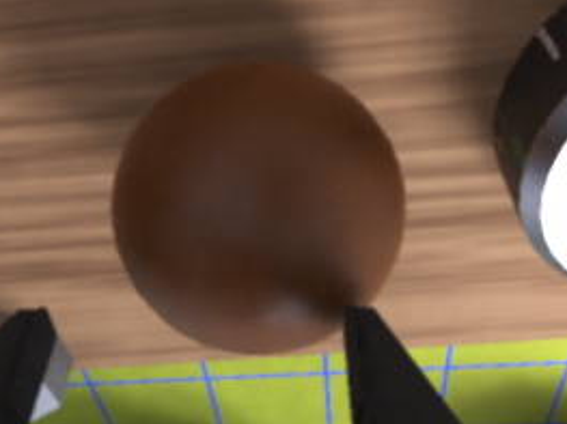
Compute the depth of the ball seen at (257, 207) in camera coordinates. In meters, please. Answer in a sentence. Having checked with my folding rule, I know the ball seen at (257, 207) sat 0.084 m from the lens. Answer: It's 0.084 m, as stated.
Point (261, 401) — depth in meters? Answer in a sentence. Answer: The depth is 0.194 m.
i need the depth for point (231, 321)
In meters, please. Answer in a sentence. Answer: That's 0.09 m.
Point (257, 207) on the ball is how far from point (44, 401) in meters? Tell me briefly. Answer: Straight line: 0.112 m.
